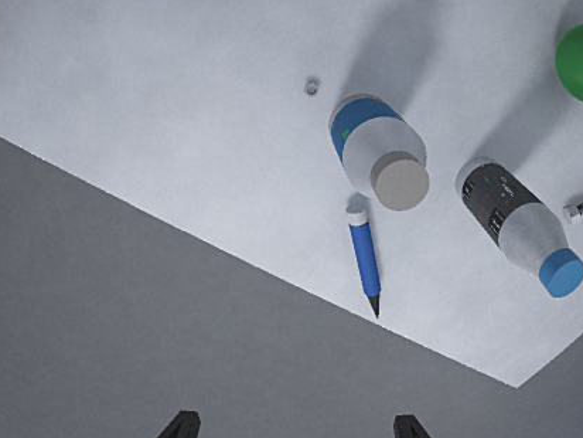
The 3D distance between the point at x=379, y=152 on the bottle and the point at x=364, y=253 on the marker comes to 0.141 meters.
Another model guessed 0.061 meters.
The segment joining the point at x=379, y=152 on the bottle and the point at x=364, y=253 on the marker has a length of 0.141 meters.
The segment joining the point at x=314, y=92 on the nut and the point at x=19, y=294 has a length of 1.494 meters.
